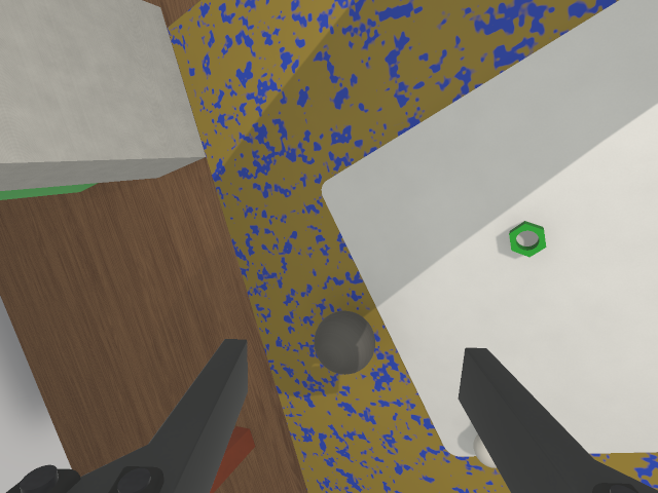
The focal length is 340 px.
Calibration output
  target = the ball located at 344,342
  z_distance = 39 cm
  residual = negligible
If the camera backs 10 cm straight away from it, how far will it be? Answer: 49 cm
